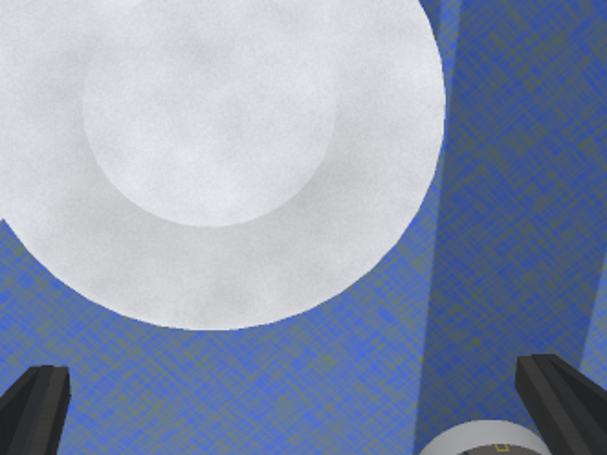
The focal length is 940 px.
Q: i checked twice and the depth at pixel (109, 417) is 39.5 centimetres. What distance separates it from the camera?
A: 39.5 centimetres
